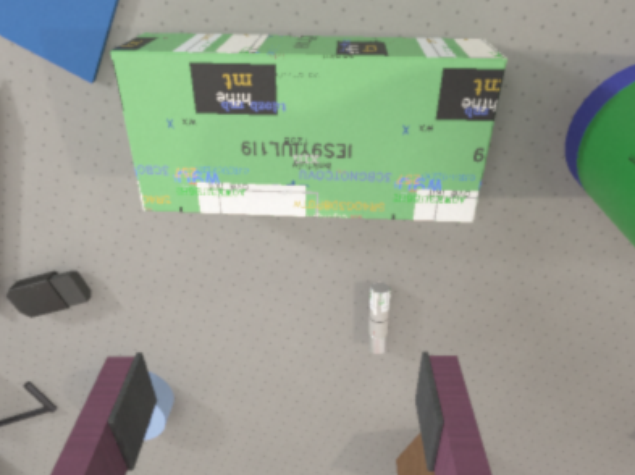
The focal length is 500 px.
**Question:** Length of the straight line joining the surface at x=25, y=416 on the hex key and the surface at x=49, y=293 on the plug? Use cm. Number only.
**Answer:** 12.8

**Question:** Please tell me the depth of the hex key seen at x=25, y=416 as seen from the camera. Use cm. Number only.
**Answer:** 34

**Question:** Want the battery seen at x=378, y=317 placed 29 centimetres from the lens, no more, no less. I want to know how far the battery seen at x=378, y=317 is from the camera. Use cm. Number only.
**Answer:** 26.8

